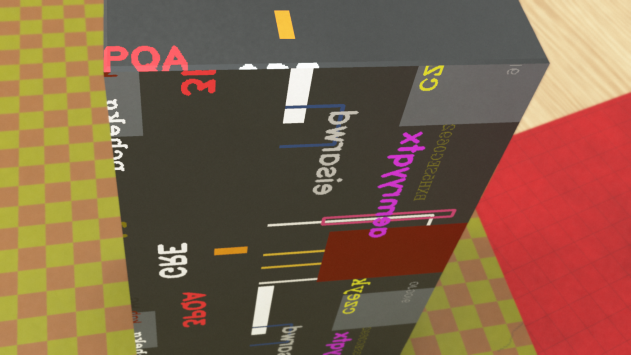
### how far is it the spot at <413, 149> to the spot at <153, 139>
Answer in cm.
roughly 6.3 cm

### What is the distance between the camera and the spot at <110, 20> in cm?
roughly 15.9 cm

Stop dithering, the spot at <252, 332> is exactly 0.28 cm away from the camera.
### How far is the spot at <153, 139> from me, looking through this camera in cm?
roughly 16.9 cm

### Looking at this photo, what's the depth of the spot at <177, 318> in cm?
roughly 23.7 cm

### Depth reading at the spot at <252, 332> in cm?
0.28 cm can't be right. It looks like about 25.3 cm.

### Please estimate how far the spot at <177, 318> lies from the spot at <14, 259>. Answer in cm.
roughly 10.7 cm

